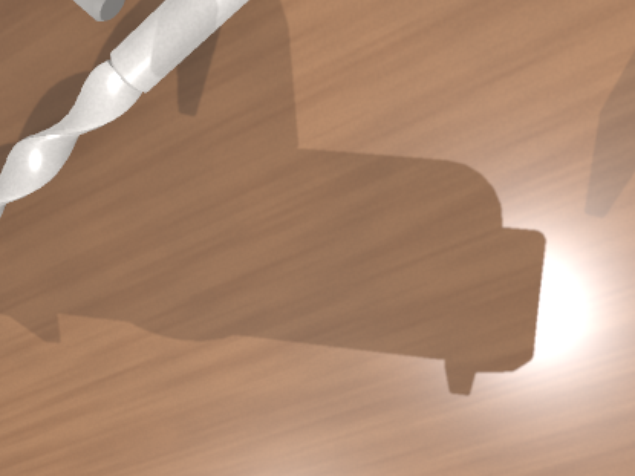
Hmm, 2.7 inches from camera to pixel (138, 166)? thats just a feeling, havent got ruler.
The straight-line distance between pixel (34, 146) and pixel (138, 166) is 0.9 inches.
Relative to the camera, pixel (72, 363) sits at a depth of 6.4 inches.
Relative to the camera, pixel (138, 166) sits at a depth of 5.8 inches.
